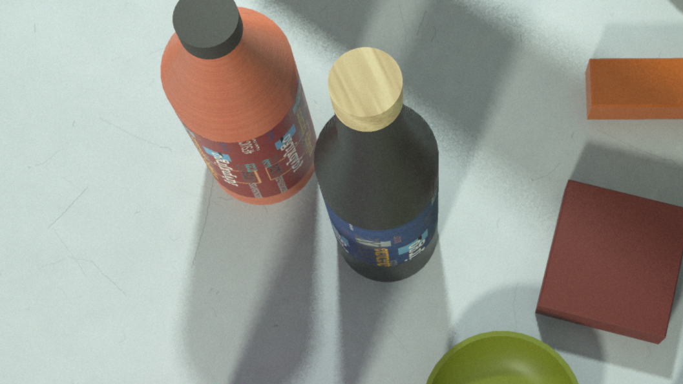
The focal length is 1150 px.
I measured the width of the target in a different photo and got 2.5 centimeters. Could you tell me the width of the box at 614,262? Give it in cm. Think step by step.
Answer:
Distance from the camera: about 65.3 cm
Edges: (550, 246), (678, 277)
Size in pixels = sqrt((678 - 550)^2 + (277 - 246)^2) = 132 px
True size = distance from the camera * size in pixels / focal length = 65.3 * 132 / 1150 = 7.5 cm
